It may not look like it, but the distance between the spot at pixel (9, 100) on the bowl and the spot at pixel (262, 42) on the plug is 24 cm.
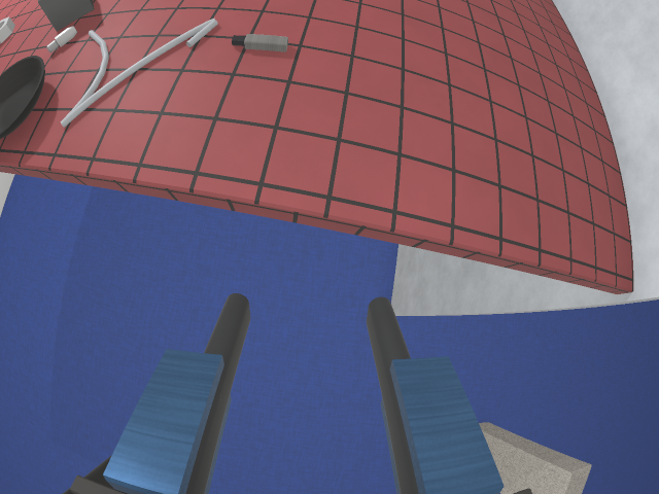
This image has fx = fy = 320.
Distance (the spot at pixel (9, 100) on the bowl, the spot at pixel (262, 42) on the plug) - 24 cm
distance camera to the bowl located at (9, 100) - 15 cm
